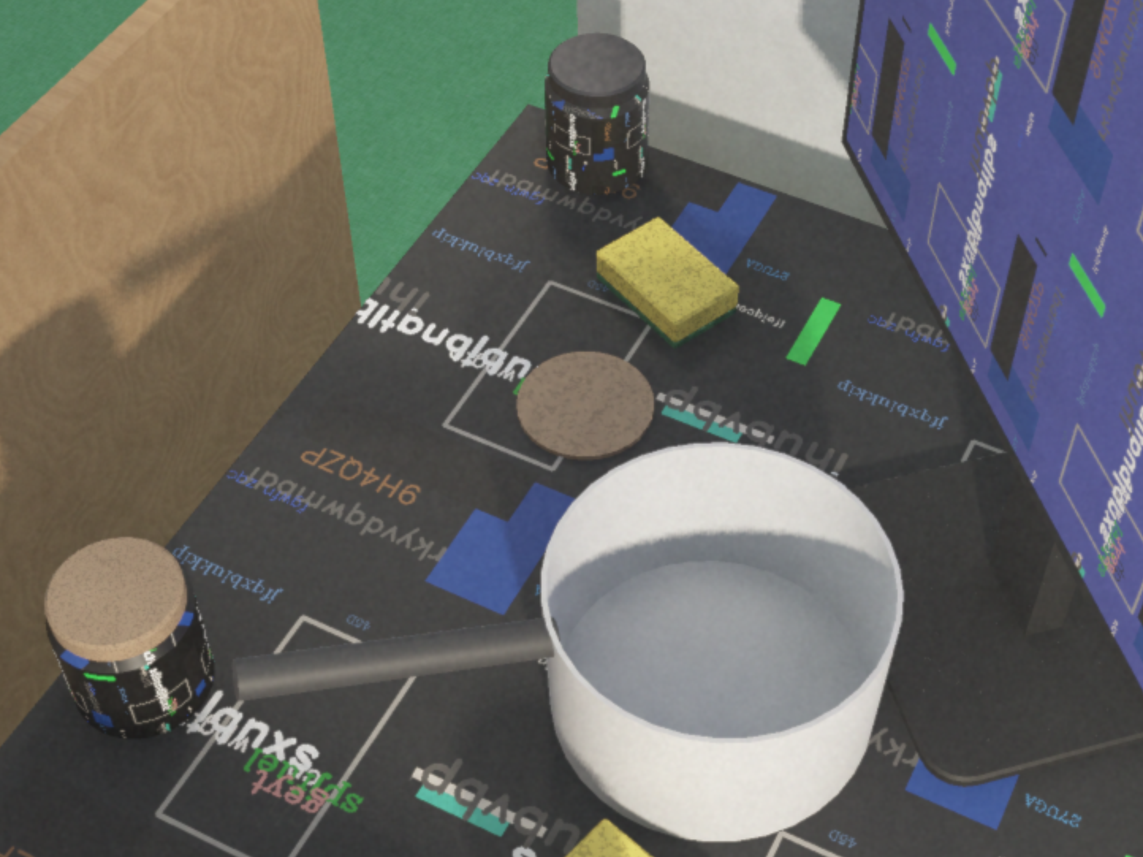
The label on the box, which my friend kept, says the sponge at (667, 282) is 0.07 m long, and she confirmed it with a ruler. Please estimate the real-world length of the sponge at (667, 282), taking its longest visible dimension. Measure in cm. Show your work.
True size = 7.0 cm (from the question)
Answer: 7.0 cm
